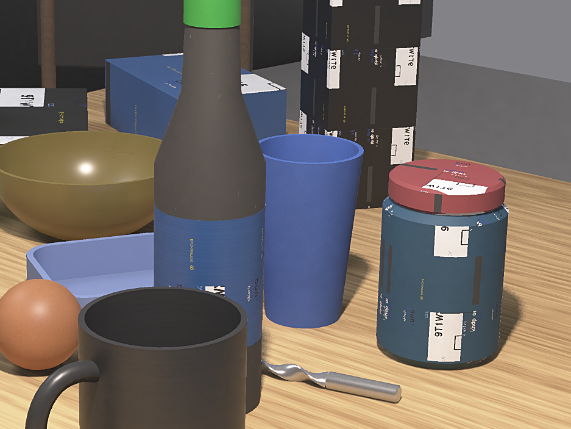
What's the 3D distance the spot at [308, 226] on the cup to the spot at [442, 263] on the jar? Roughly 0.095 m
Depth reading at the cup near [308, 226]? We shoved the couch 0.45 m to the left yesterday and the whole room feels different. Roughly 0.935 m
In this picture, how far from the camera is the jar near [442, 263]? Roughly 0.883 m
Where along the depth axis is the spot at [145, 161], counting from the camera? Roughly 1.175 m
